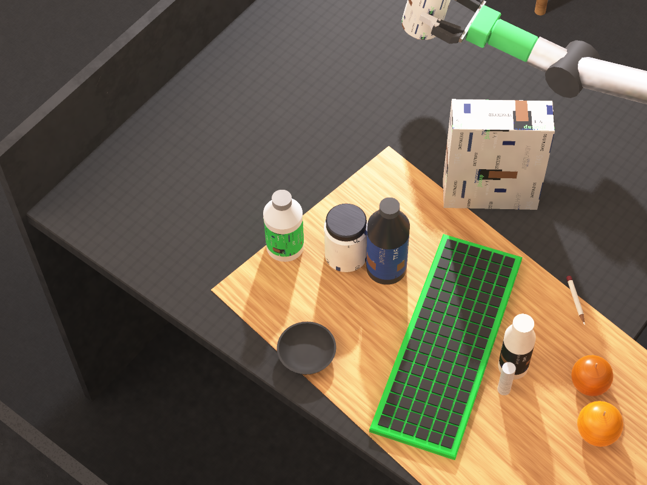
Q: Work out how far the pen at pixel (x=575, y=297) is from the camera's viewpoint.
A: 6.4 ft.
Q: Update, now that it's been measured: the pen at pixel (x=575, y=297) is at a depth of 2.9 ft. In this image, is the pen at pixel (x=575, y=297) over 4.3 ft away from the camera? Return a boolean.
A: False
